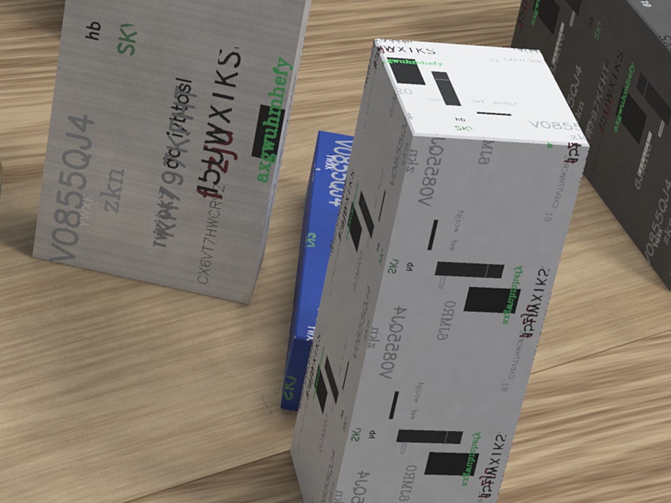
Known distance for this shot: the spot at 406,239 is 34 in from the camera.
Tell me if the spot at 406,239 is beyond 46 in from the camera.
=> no
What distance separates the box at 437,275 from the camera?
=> 34 in
